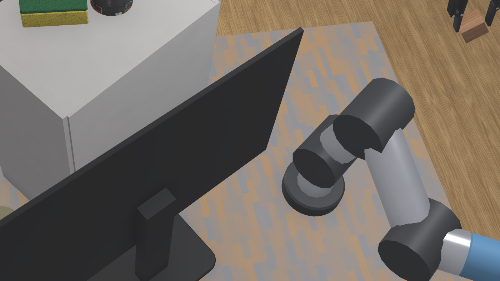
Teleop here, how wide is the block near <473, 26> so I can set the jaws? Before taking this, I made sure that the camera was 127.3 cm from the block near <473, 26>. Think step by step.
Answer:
Distance ≈ 127.3 cm (from the question)
Opposite edges: (460, 31), (483, 19)
Size in pixels = sqrt((483 - 460)^2 + (31 - 19)^2) = 26 px
Focal length ≈ 710 px
True size = distance * size in pixels / focal length = 127.3 * 26 / 710 = 4.7 cm
